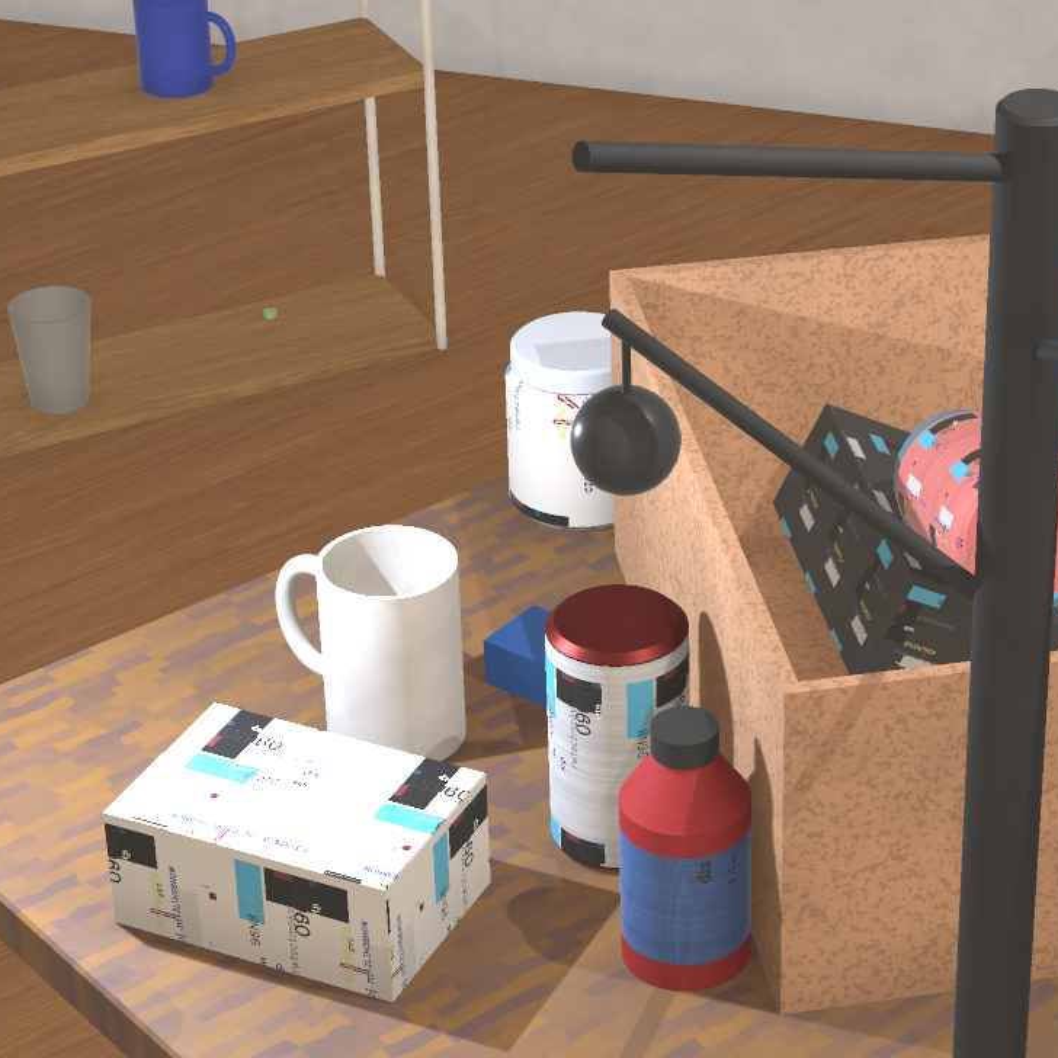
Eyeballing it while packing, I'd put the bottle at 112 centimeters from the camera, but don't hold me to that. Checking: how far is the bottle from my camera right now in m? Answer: Approx. 1.43 m.
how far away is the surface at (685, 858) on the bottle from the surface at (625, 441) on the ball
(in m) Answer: Approx. 0.27 m.
